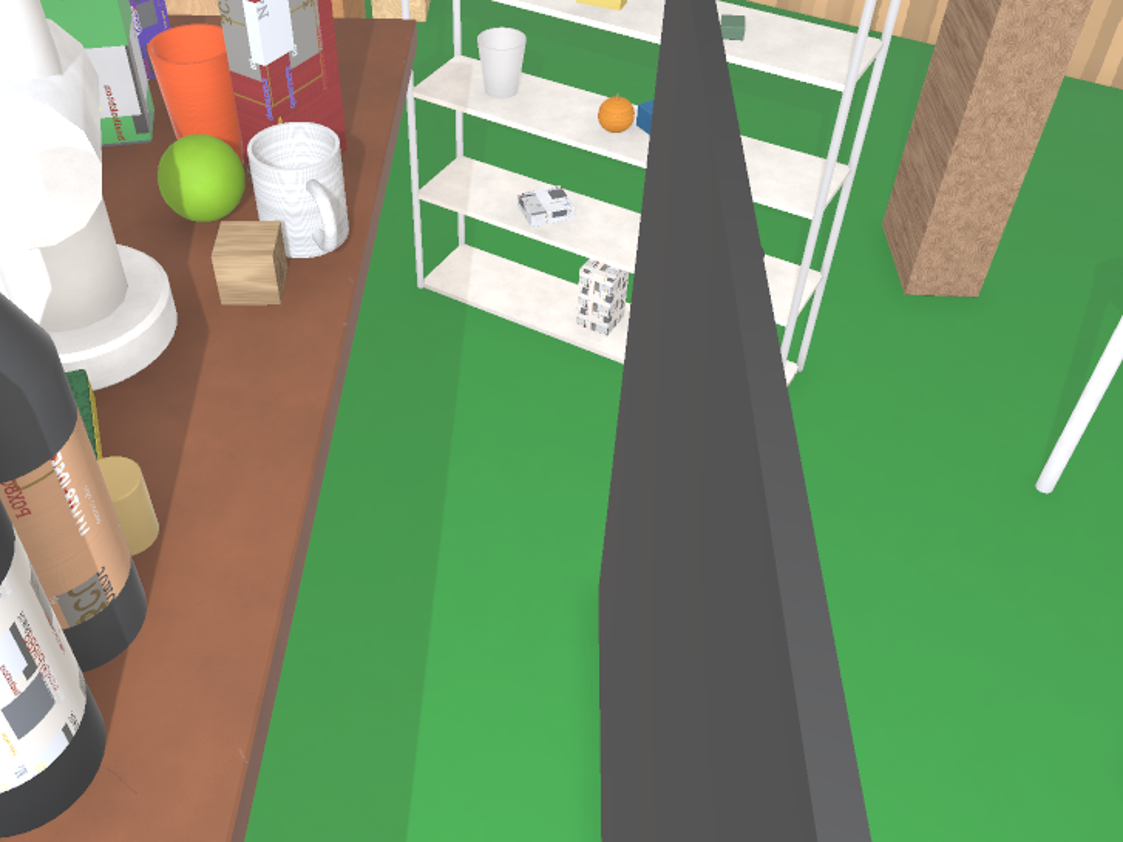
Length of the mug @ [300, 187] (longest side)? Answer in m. 0.104
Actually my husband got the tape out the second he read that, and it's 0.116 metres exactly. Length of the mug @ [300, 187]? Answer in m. 0.116
